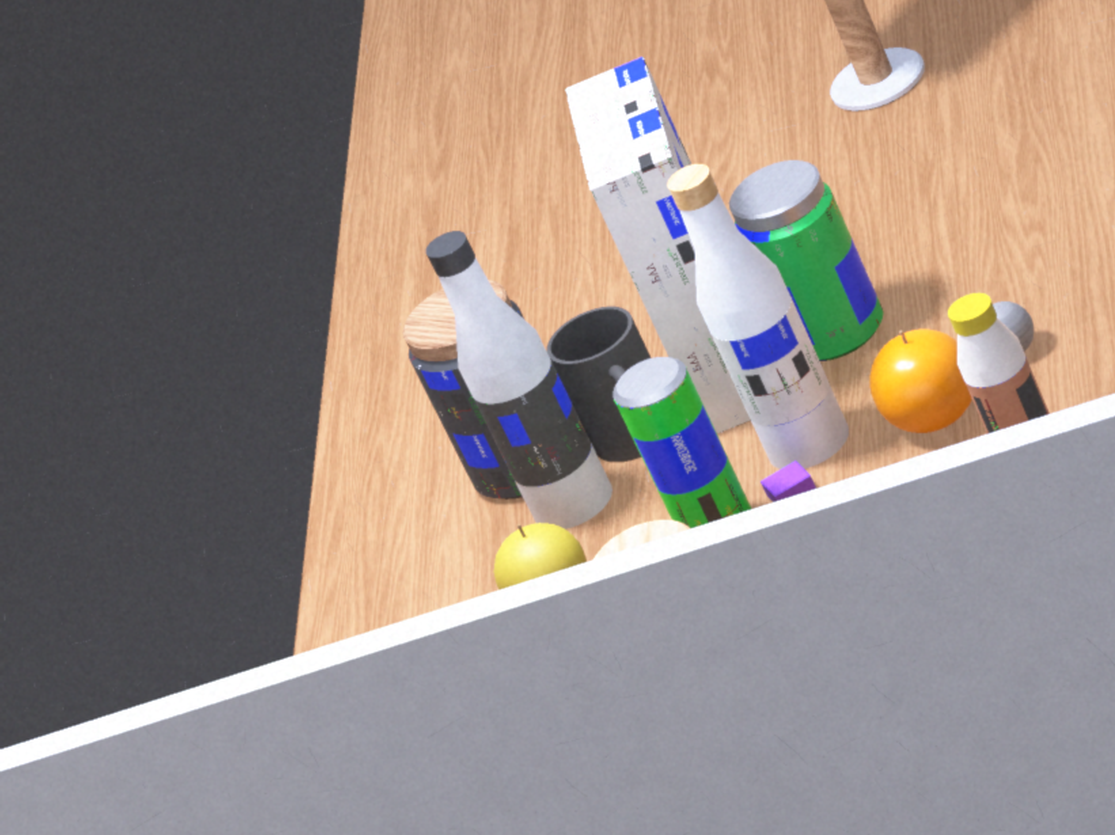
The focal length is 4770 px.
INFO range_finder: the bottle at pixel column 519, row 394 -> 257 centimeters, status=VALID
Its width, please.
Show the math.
Distance ≈ 257.0 cm (as stated)
Endpoints: (475, 397), (550, 359)
Span in the image = √((550 − 475)² + (397 − 359)²) = 84 px
True span = distance × span in the image ÷ focal length = 257.0 × 84 ÷ 4770 = 4.5 cm
